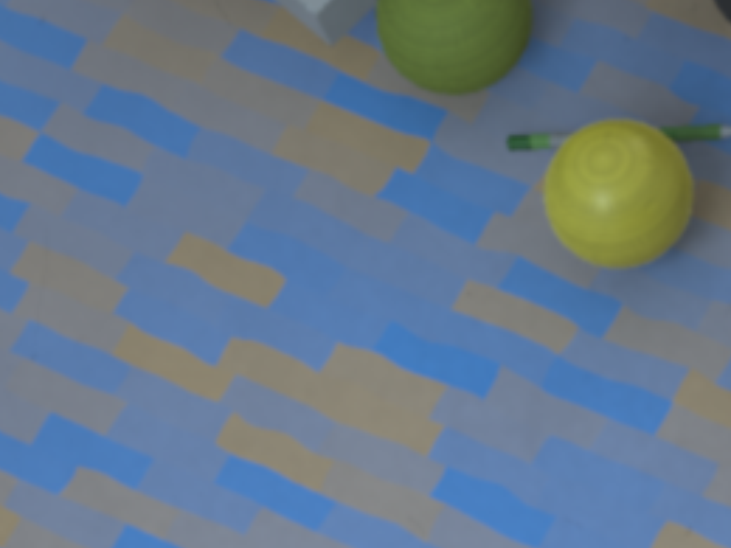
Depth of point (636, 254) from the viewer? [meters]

2.51 m

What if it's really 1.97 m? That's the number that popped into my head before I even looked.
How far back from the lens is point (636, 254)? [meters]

2.51 m

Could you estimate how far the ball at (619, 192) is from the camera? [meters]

2.49 m

